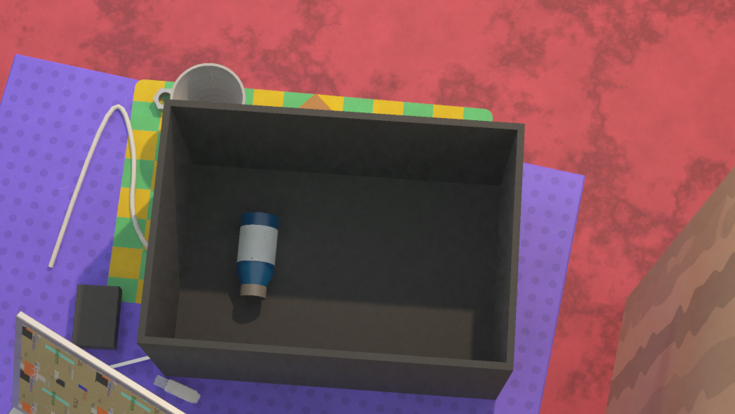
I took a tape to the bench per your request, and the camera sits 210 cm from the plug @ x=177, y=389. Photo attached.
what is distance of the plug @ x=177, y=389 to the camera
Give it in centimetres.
210 cm.
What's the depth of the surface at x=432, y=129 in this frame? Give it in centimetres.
196 cm.
